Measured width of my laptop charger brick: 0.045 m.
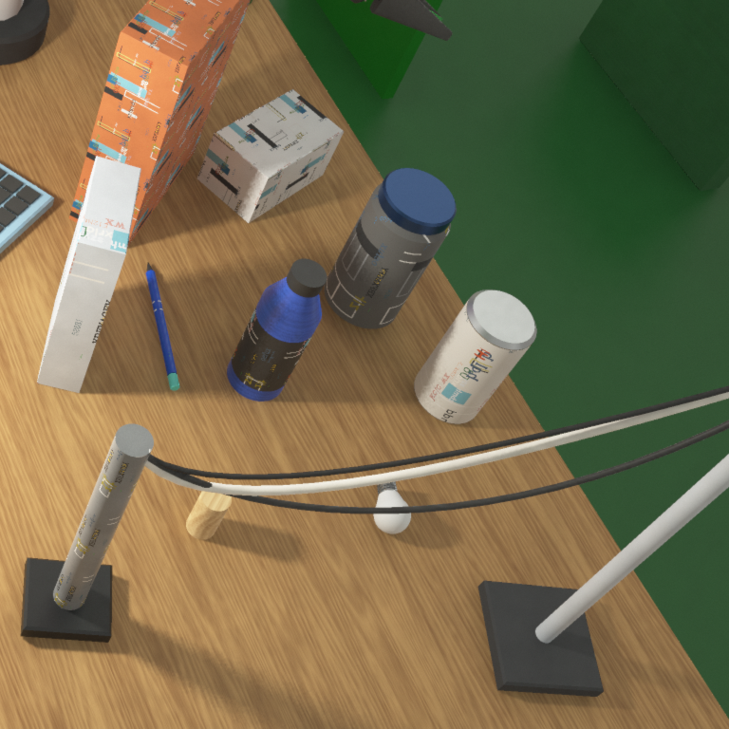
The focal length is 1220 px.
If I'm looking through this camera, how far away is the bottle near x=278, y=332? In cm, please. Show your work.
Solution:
True size: about 5.2 cm
Opposite edges: (252, 315), (308, 343)
Size in the image = sqrt((308 - 252)^2 + (343 - 315)^2) = 63 px
Distance = focal length * true size / size in the image = 1220 * 5.2 / 63 = 100.7 cm
